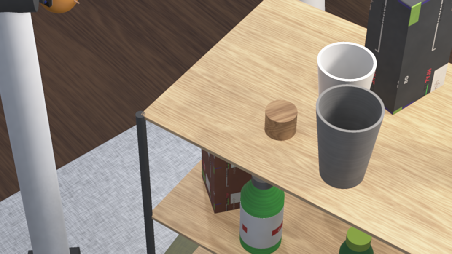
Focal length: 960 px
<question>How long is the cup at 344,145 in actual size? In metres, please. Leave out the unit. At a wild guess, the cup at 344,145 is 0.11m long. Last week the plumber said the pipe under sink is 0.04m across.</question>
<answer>0.118</answer>
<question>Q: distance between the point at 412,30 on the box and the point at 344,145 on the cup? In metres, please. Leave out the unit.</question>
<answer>0.166</answer>
